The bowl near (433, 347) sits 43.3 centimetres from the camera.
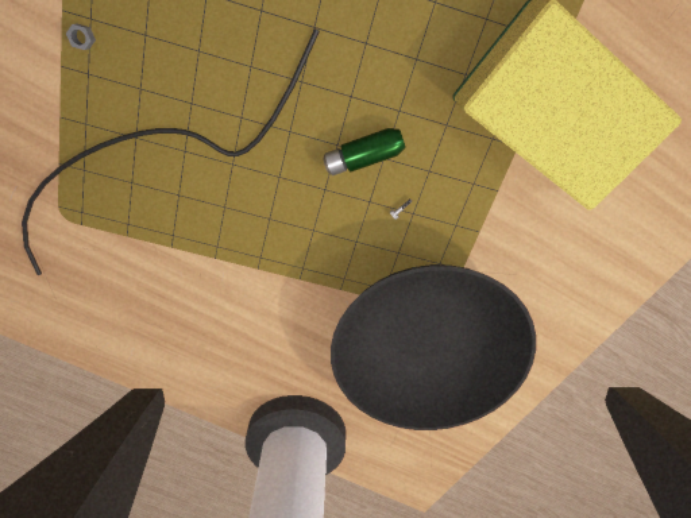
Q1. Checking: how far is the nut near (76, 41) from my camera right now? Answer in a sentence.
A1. Along the camera's viewing axis, the nut near (76, 41) is 32.3 centimetres out.

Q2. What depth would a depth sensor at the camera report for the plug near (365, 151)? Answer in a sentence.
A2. Measured from the camera, the plug near (365, 151) is 33.8 centimetres away.

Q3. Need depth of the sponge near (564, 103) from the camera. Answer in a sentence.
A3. The distance from the camera to the sponge near (564, 103) is 30.1 centimetres.

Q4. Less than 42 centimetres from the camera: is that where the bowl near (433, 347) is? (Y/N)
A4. N

